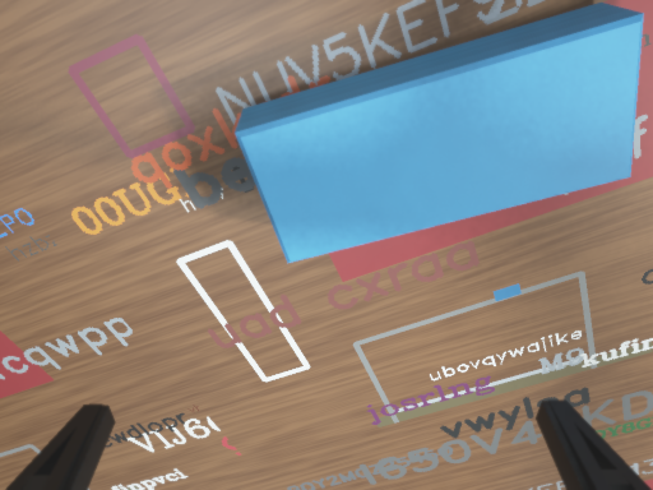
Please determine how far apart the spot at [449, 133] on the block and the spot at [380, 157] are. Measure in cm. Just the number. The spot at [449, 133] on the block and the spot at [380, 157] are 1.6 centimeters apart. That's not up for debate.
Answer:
1.6
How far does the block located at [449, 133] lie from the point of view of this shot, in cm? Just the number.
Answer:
10.6
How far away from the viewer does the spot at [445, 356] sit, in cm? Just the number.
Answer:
17.3
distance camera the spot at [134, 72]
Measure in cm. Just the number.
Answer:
11.5
